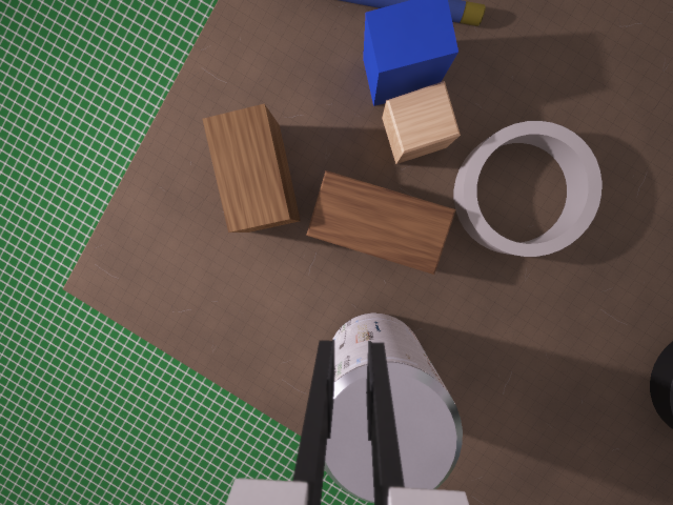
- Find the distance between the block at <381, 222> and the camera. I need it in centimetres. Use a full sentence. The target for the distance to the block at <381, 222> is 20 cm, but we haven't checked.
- In camera coordinates, the block at <381, 222> has a depth of 23.7cm.
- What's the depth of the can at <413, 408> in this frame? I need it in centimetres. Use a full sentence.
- The distance from the camera to the can at <413, 408> is 16.6cm.
